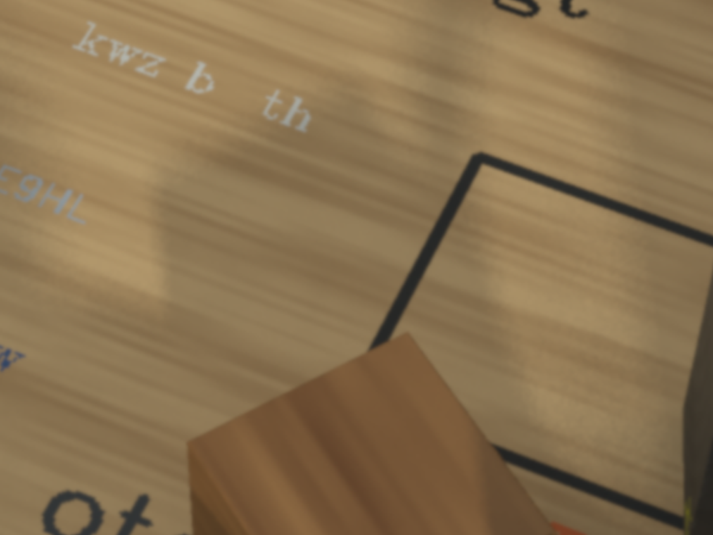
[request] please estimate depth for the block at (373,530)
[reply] about 41 cm
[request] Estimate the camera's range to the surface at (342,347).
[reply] about 47 cm
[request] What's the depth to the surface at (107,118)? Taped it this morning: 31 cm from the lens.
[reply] 31 cm
